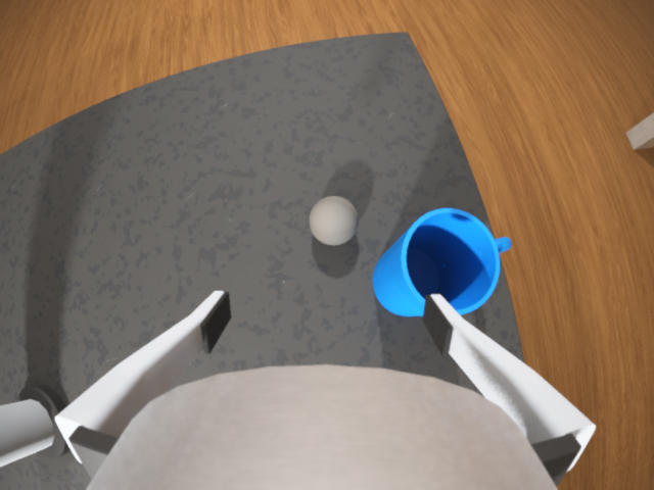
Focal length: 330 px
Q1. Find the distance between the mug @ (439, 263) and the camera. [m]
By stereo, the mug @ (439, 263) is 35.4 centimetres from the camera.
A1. The camera sees the mug @ (439, 263) at a depth of 0.354m.

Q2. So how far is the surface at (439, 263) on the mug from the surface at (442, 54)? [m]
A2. A string stretched from the surface at (439, 263) on the mug to the surface at (442, 54) would measure 1.516m.

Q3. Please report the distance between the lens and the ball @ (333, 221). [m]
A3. Measured from the camera, the ball @ (333, 221) is 0.329m away.

